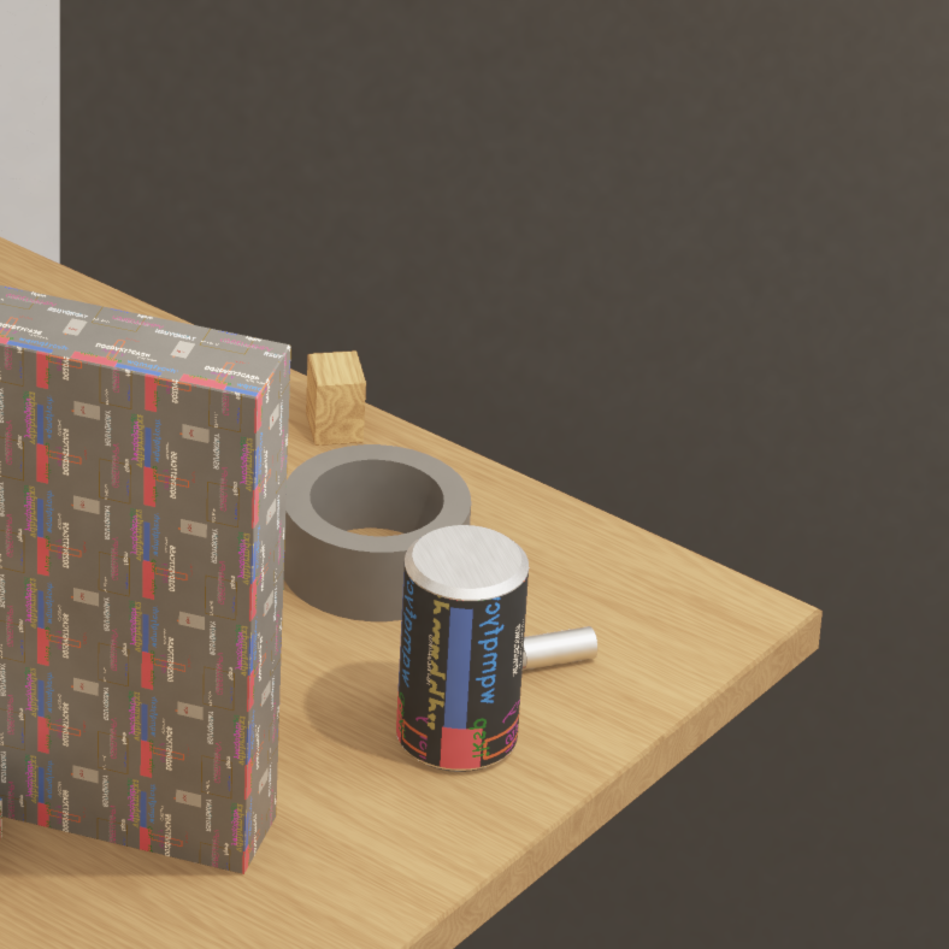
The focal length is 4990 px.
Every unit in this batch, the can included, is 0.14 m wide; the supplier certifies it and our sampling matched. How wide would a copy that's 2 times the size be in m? 0.28 m
